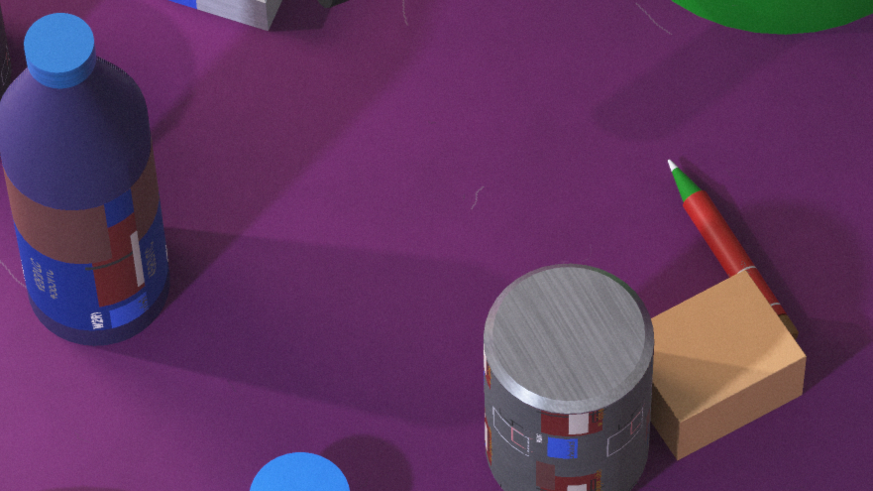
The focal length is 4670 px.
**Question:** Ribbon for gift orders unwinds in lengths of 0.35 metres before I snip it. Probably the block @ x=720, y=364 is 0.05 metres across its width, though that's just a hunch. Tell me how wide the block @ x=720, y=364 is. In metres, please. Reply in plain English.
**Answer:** 0.07 metres wide.

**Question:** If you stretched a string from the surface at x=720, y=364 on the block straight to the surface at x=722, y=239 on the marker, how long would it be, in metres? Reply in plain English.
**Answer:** Estimated: 0.08 metres.

